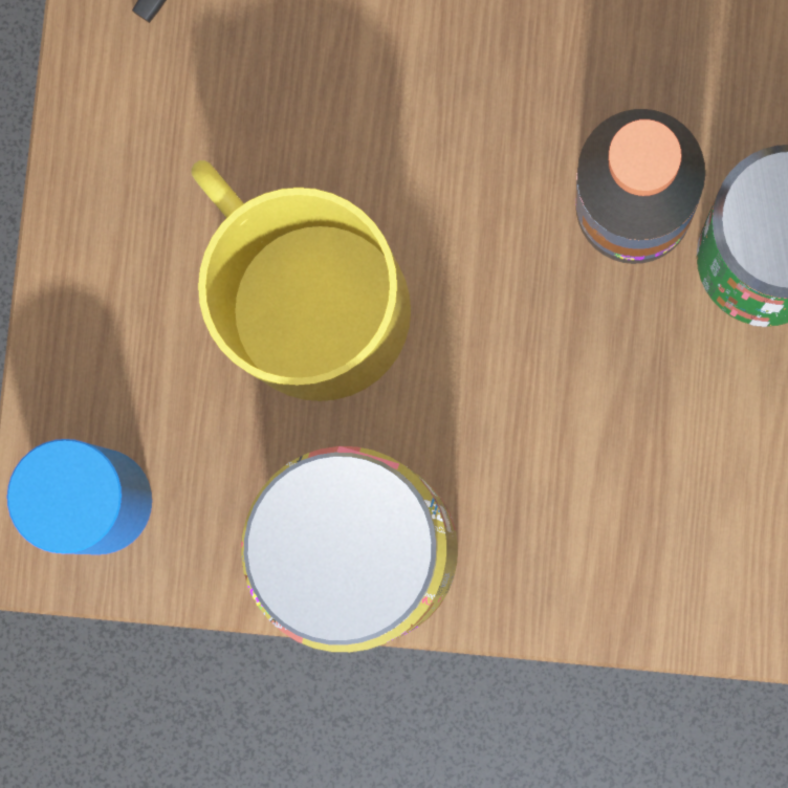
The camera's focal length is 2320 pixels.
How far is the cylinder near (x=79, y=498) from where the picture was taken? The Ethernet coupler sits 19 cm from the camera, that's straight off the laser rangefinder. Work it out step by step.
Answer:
Physical size: about 4.9 cm
Edge pixels: (79, 441), (79, 553)
Apparent size = 553 - 441 = 112 px
Distance = focal length * physical size / apparent size = 2320 * 4.9 / 112 = 101.5 cm
